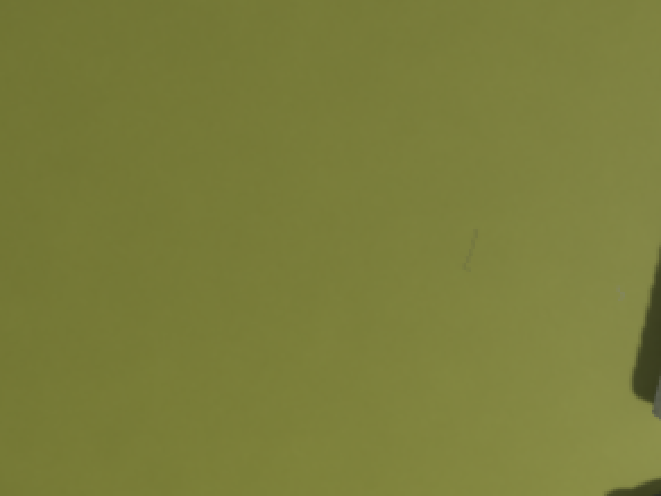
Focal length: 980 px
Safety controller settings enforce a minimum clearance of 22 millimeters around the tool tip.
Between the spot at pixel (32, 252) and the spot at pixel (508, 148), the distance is 92 millimeters.
